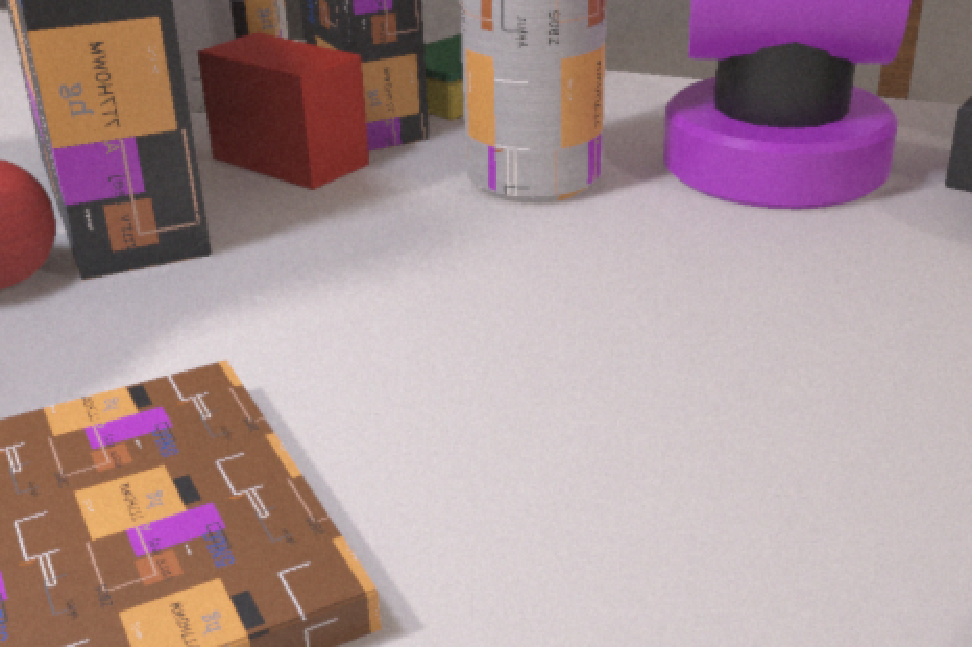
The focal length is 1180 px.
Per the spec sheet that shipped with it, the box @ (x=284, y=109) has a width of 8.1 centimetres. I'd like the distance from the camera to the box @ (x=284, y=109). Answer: ~55.7 centimetres
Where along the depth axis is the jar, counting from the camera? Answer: ~51.2 centimetres
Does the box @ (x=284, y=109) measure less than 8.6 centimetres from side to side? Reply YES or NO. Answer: YES
